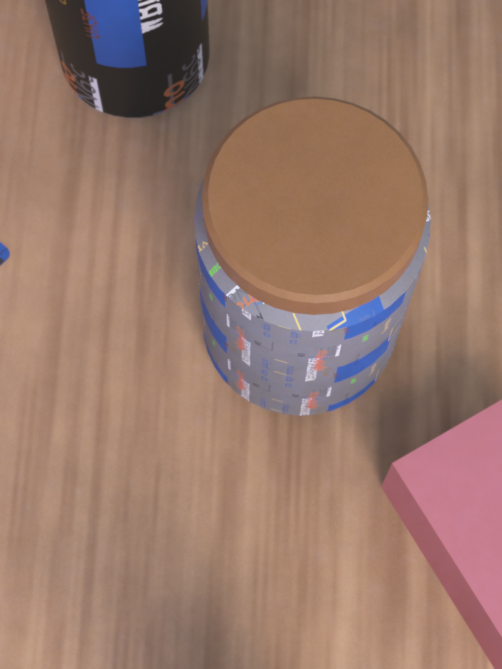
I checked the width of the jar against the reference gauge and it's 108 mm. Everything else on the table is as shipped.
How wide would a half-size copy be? 54 mm
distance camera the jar 584 mm
